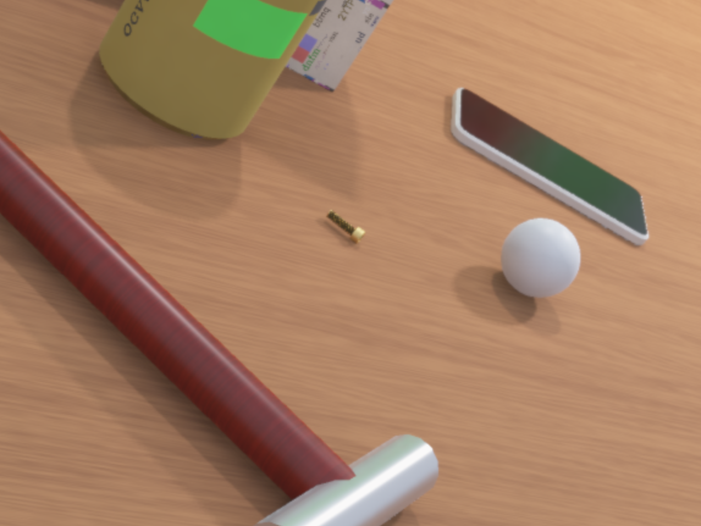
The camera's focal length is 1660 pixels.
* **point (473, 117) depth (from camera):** 1.04m
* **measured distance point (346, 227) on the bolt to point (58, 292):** 0.21m
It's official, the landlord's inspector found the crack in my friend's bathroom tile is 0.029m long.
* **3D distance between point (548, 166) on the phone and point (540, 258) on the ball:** 0.18m
